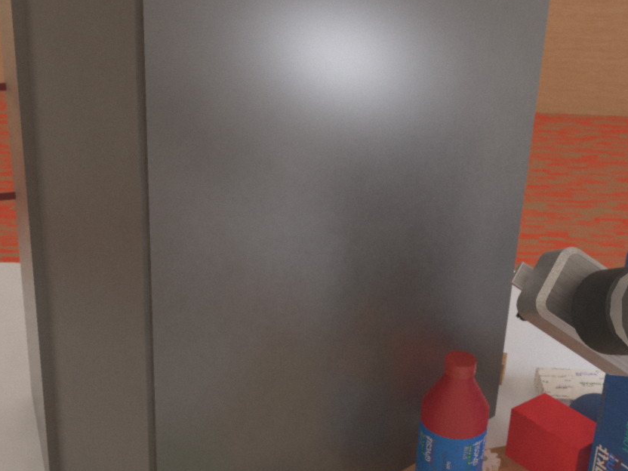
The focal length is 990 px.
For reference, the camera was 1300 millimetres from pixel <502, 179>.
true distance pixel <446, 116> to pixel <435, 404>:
354 millimetres.
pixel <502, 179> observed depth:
1300 millimetres.
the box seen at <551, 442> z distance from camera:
1327 millimetres.
